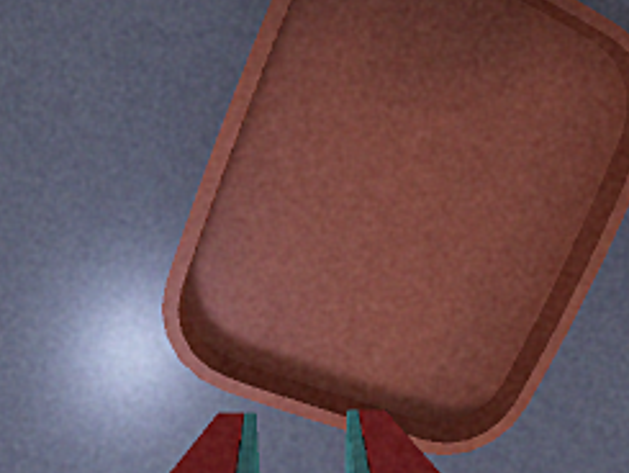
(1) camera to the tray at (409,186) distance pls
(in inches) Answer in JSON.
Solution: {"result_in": 8}
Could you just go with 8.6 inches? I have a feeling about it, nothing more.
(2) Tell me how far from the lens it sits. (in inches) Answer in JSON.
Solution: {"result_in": 8}
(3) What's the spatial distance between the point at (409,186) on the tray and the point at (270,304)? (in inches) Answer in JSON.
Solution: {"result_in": 2.5}
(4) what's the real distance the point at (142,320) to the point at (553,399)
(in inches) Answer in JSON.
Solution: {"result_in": 6.5}
